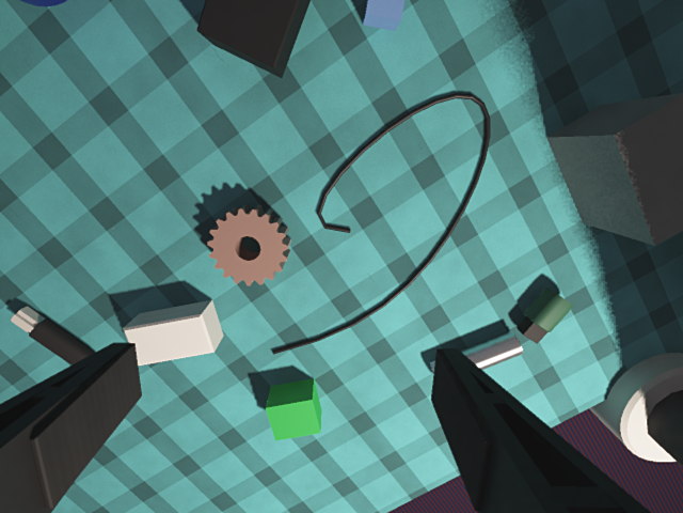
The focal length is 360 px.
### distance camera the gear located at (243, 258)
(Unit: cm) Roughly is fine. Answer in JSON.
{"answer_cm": 24}

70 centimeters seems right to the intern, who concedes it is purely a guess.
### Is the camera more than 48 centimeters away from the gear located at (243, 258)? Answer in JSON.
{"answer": false}

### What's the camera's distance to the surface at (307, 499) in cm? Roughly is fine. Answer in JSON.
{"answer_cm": 32}

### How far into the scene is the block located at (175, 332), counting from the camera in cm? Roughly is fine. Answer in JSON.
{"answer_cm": 24}

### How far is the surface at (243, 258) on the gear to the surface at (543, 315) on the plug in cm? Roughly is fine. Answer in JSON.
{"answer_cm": 21}

